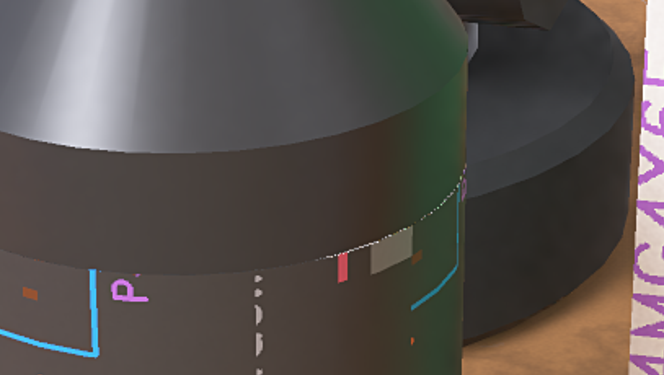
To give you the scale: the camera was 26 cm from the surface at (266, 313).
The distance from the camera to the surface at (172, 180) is 25.3 cm.
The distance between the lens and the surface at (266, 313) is 26 cm.
